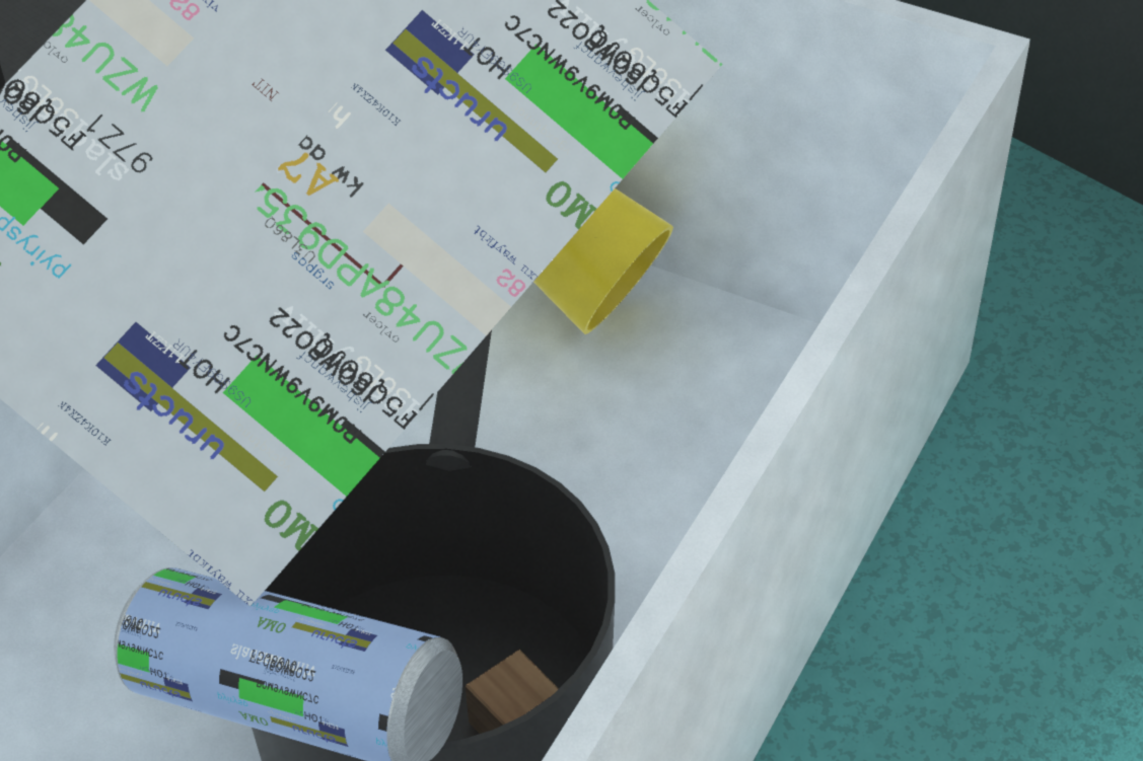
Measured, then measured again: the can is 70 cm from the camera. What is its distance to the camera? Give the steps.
Depth = 70.0 cm (from the question)
No estimate is needed, so the answer is 70.0 cm.
